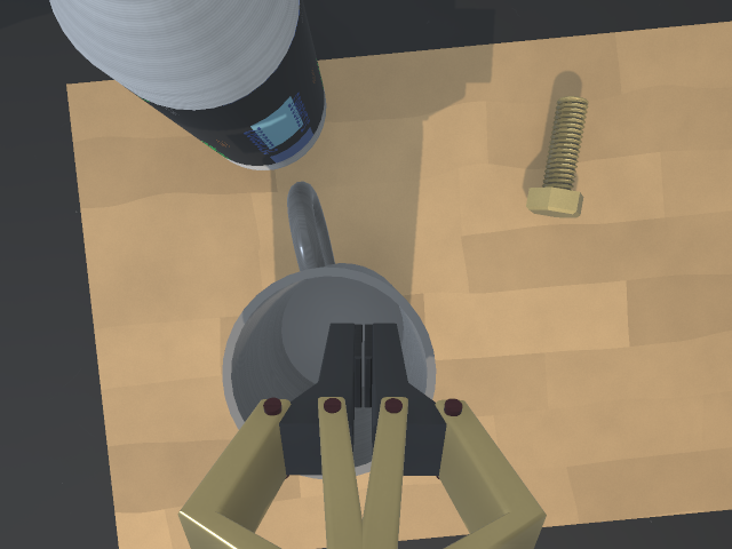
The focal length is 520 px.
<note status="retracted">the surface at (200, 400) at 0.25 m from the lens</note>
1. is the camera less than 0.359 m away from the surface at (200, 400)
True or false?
true
